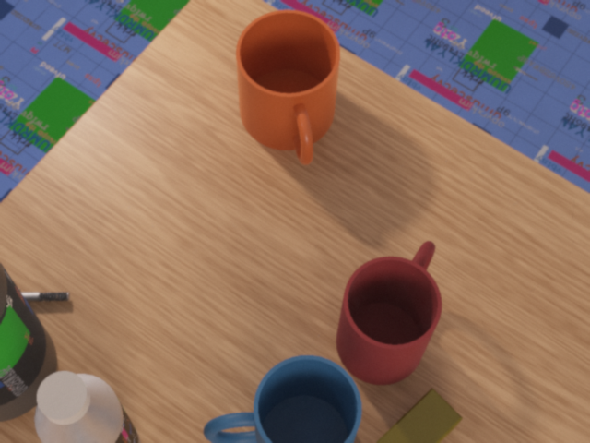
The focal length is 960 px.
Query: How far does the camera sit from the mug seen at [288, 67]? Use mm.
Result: 870 millimetres
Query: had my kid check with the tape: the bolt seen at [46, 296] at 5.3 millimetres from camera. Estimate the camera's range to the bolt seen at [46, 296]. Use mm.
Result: That 5.3 millimetres doesn't fit this picture. I'd estimate 770 millimetres.
